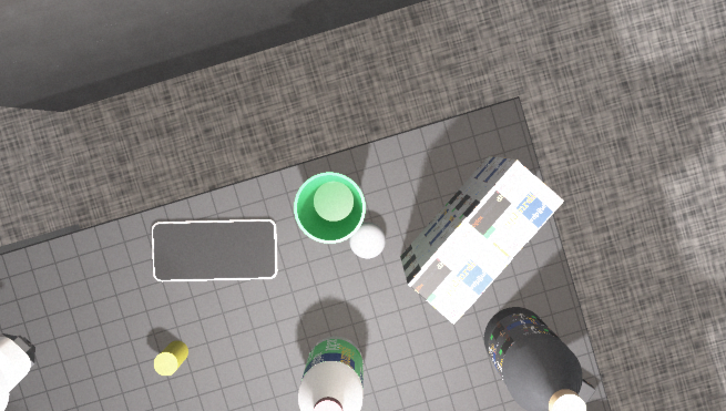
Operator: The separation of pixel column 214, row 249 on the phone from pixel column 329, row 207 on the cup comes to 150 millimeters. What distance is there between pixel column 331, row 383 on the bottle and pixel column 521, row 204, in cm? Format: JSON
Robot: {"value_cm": 27.4}
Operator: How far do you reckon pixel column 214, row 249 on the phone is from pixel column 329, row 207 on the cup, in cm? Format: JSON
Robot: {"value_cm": 15}
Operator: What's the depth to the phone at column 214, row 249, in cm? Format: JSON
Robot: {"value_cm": 113.5}
